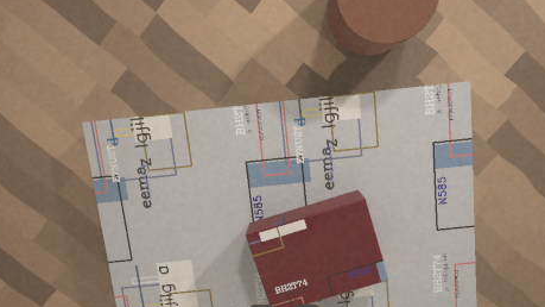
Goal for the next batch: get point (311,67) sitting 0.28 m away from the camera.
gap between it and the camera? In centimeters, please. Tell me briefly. Looks like 23.8 cm.
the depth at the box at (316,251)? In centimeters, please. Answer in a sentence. I'd estimate 21.1 cm.
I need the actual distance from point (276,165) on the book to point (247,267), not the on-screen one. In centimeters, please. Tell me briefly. Around 7 cm.
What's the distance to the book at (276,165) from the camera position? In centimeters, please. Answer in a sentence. It's 23.1 cm away.
